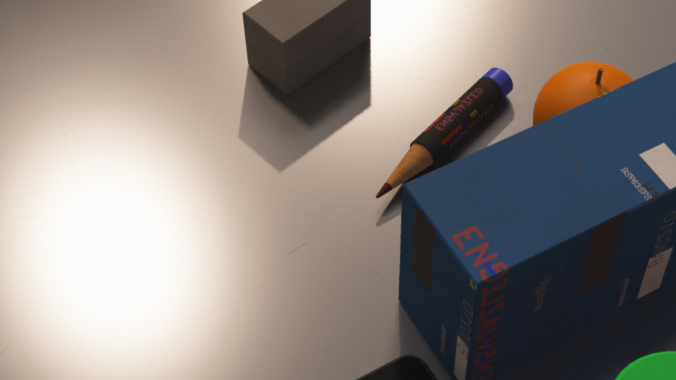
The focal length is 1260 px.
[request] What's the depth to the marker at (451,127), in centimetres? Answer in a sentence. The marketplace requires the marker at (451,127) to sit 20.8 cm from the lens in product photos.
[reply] It's roughly 67.7 cm from the lens.
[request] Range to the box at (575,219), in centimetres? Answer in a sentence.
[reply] The box at (575,219) sits about 54 cm away.
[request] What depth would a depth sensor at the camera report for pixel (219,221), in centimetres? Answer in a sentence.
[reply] It's roughly 66.3 cm from the lens.
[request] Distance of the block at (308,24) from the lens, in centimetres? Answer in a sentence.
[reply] Its depth is about 69 cm.
